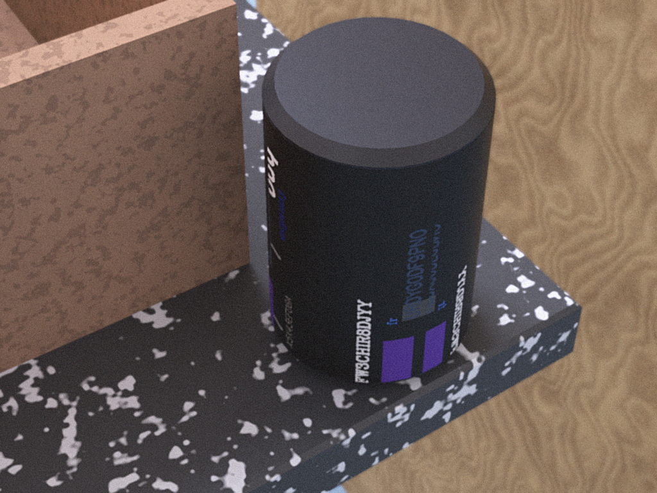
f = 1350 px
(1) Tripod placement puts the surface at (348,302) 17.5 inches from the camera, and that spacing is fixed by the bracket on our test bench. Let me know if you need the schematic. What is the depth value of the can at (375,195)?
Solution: That's 16.1 inches.
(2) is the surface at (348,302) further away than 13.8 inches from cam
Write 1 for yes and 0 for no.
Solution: 1
